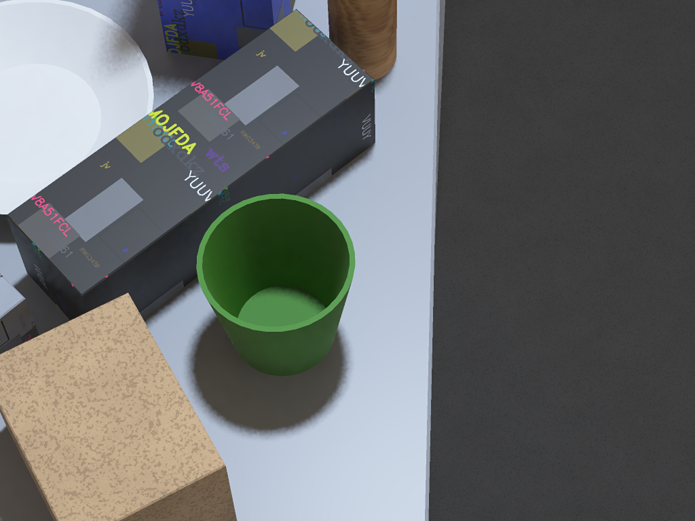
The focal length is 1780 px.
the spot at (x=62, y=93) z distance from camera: 1074 millimetres
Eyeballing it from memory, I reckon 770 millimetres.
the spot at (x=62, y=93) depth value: 1074 millimetres
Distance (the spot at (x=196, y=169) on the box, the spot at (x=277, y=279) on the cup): 80 millimetres
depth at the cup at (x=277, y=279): 1002 millimetres
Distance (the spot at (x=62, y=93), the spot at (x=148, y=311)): 160 millimetres
